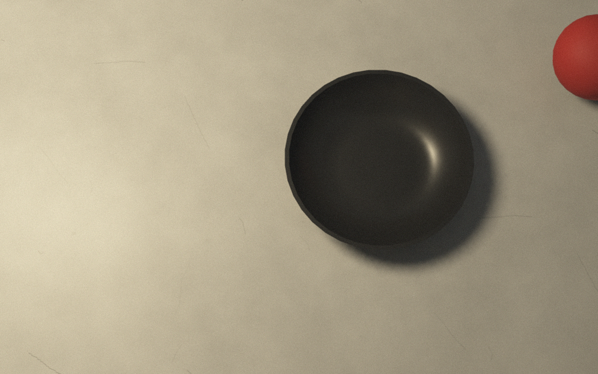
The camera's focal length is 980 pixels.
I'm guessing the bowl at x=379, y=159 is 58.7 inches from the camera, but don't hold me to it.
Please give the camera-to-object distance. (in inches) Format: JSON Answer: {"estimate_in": 27.3}
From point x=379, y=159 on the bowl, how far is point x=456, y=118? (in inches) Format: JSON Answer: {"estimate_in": 2.4}
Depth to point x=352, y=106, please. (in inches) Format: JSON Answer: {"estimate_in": 27.5}
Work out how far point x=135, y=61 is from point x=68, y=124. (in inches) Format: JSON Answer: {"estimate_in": 2.6}
